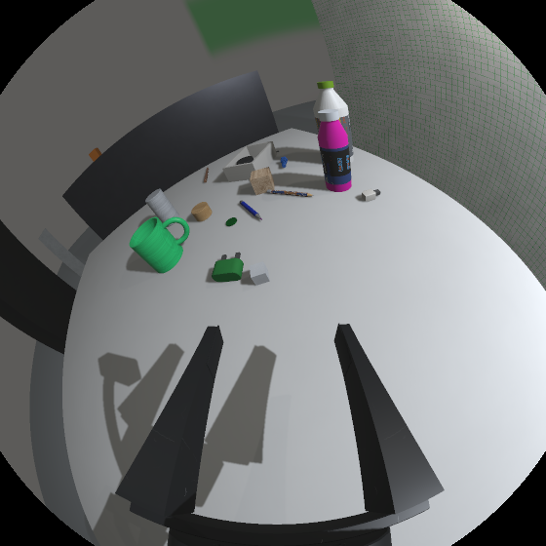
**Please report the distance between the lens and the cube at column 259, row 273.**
237 mm

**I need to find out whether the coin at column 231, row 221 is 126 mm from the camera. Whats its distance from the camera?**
343 mm

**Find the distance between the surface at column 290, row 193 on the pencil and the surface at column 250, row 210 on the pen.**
76 mm

